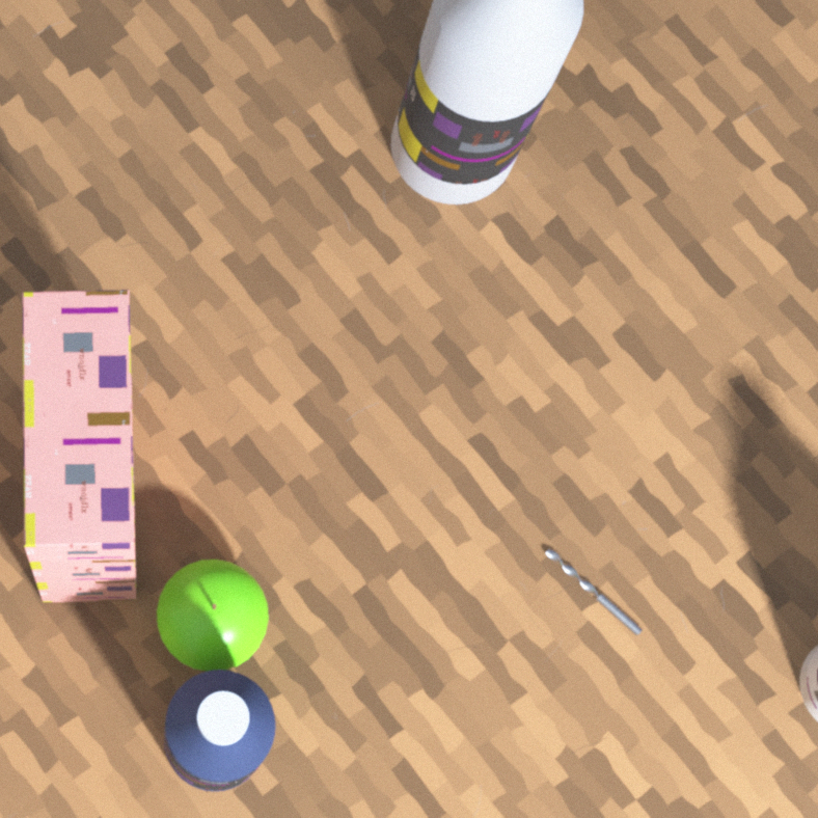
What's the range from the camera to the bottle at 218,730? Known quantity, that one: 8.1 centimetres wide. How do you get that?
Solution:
Actual size ≈ 8.1 cm, as given
Endpoints: (166, 724), (273, 736)
Apparent size = √((273 − 166)² + (736 − 724)²) = 108 px
Focal length ≈ 2040 px
Depth = focal length × actual size / apparent size = 2040 × 8.1 / 108 = 153.0 cm
